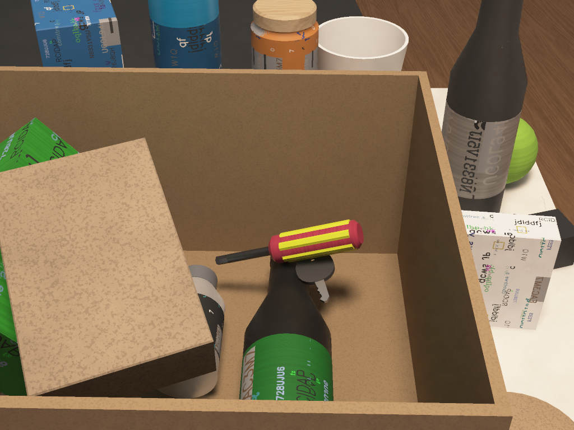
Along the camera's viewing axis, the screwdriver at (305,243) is 56.3 cm out.
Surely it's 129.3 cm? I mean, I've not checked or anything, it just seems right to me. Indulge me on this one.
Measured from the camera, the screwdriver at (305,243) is 56.3 cm away.
